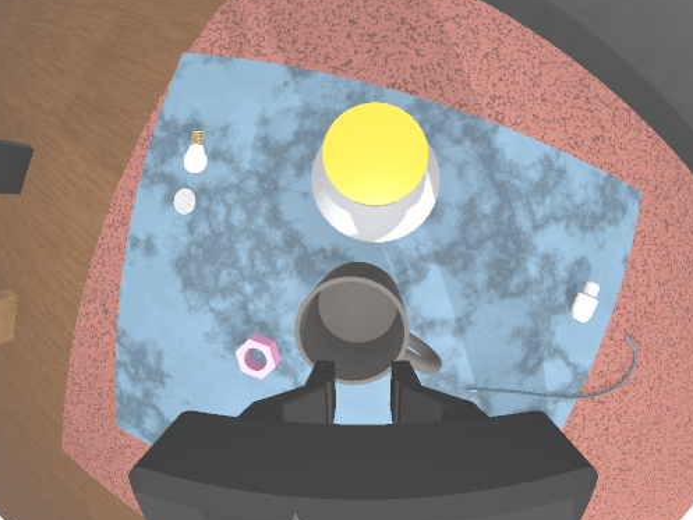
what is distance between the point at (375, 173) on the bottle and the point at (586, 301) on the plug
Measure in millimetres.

256 mm

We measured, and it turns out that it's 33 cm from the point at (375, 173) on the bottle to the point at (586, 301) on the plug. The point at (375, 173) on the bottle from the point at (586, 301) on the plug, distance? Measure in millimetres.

330 mm

